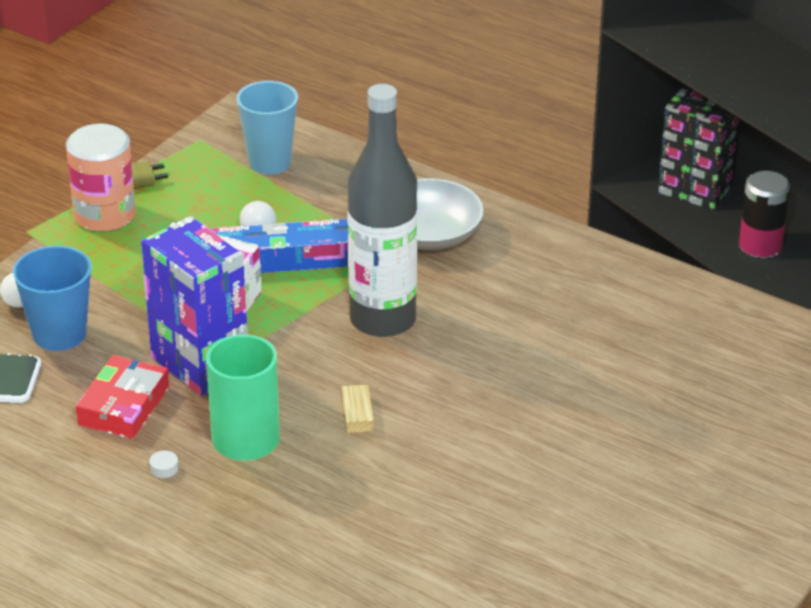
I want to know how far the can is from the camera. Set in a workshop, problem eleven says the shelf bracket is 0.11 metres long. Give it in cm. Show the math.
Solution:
True span: about 12.6 cm
Edge pixels: (96, 124), (105, 230)
Span in pixels = sqrt((105 - 96)^2 + (230 - 124)^2) = 106 px
Focal length: about 2250 px
Distance = focal length * true span / span in pixels = 2250 * 12.6 / 106 = 267.5 cm
